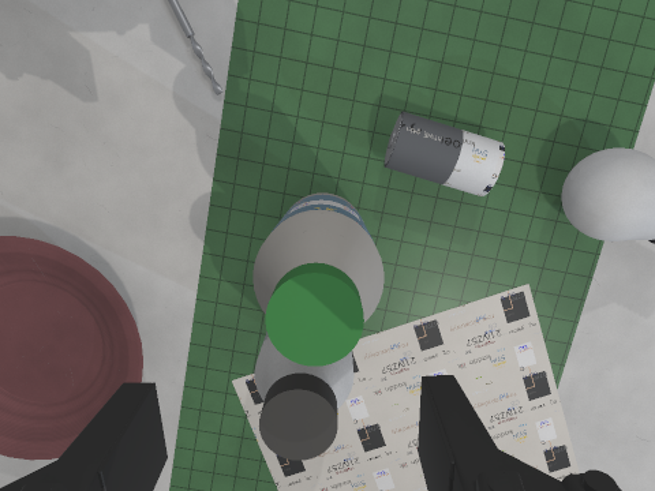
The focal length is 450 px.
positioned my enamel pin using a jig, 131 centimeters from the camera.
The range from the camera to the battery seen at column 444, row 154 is 24.3 centimeters.
